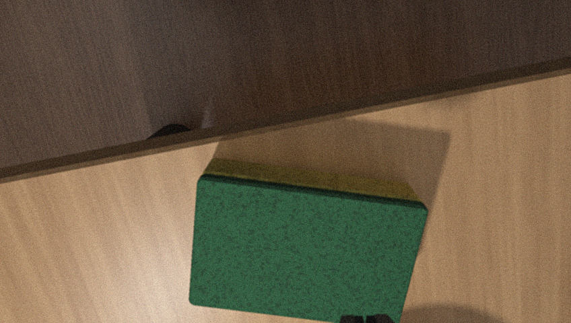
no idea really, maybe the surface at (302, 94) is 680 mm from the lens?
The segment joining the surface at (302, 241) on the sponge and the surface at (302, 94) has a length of 659 mm.
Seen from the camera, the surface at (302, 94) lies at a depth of 793 mm.
